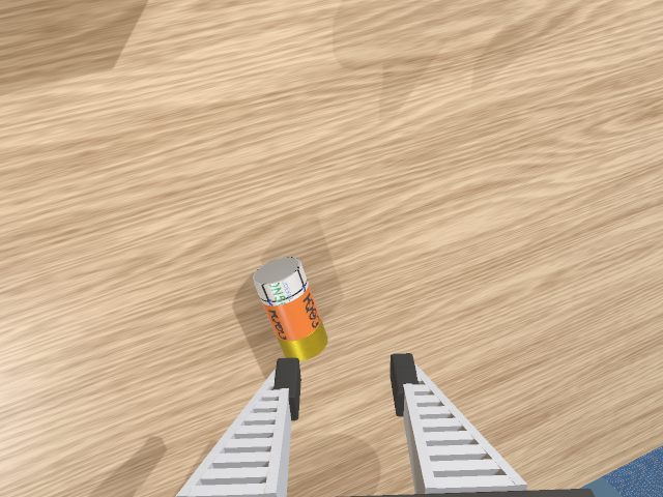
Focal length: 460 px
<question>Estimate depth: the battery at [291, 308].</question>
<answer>Its depth is about 23 cm.</answer>
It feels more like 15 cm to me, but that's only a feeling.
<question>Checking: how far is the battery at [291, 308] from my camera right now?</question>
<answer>The camera is 23 cm from the battery at [291, 308].</answer>
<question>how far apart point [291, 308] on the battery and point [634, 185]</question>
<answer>They're about 25 cm apart.</answer>
